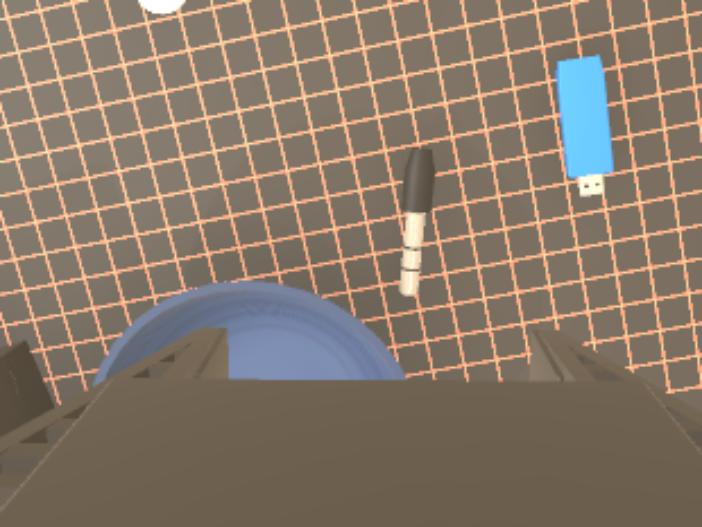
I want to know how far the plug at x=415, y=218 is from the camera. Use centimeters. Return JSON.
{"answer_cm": 28.5}
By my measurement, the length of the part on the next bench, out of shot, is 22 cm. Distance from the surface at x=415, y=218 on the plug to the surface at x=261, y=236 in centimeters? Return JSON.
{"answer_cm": 5.6}
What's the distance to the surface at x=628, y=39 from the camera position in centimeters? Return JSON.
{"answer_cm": 27.2}
